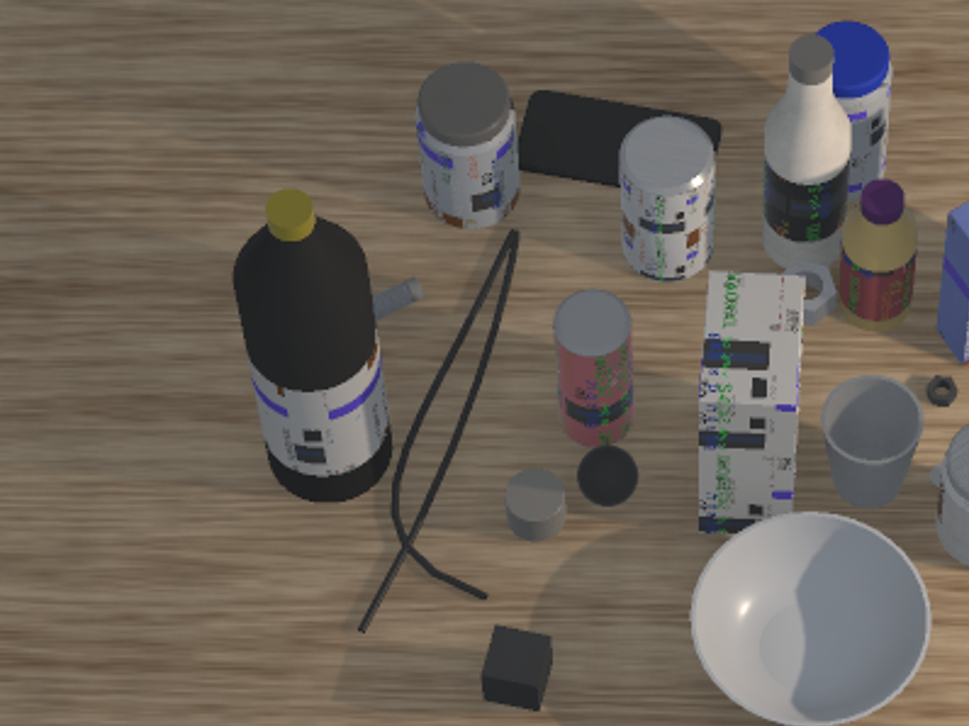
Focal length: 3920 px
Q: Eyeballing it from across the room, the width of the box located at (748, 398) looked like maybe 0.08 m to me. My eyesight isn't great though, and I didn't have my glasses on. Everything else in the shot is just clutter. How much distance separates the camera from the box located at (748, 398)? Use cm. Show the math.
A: Physical size: about 6.3 cm
Edge pixels: (699, 401), (796, 405)
Size in pixels = sqrt((796 - 699)^2 + (405 - 401)^2) = 97 px
Distance = focal length * physical size / size in pixels = 3920 * 6.3 / 97 = 254.6 cm
